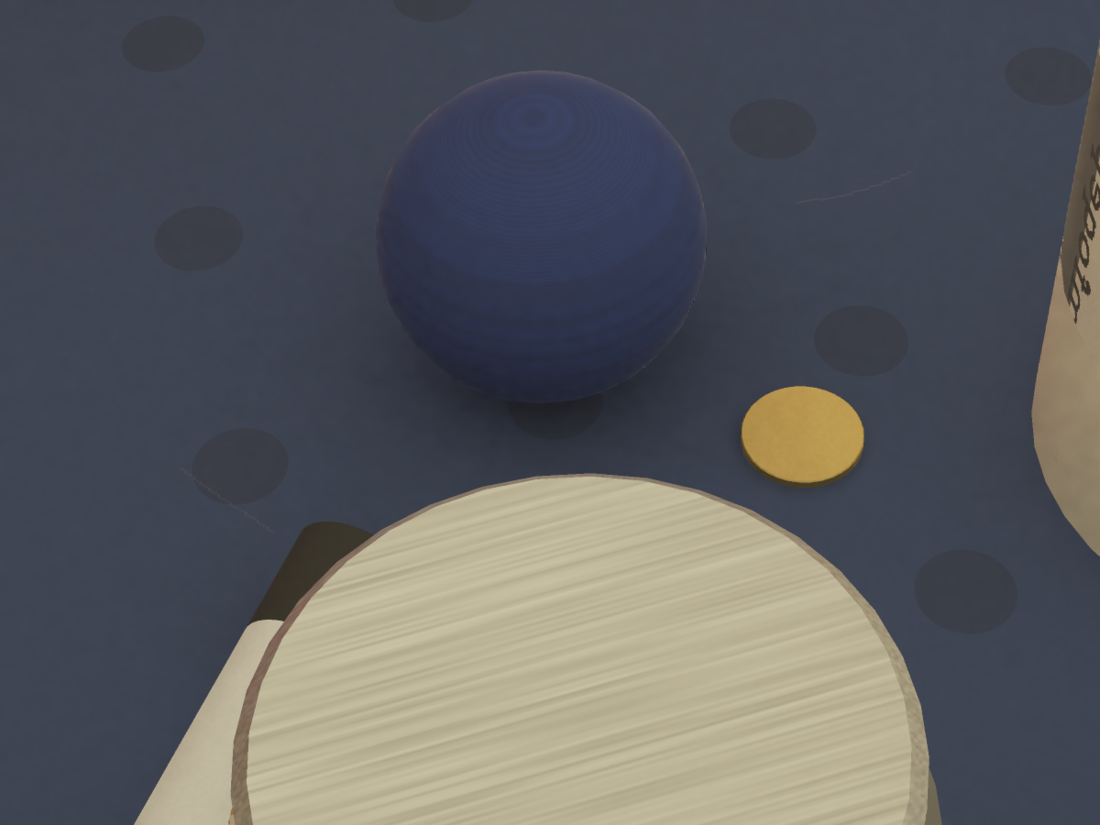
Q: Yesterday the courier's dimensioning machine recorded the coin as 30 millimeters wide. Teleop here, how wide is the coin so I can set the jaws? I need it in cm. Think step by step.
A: Physical span ≈ 3.0 cm (your figure)
No estimate is needed, so the answer is 3.0 cm.
